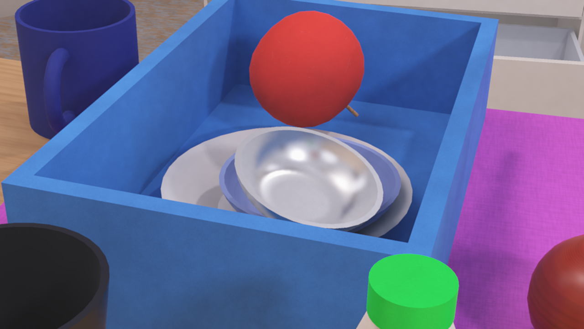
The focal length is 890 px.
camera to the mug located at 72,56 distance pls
Roughly 57.8 cm from the viewpoint.

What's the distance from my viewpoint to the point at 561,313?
About 39.7 cm from the camera.

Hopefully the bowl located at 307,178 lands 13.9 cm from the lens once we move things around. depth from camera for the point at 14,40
That's 325.4 cm.

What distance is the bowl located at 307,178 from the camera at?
48.8 cm, roughly.

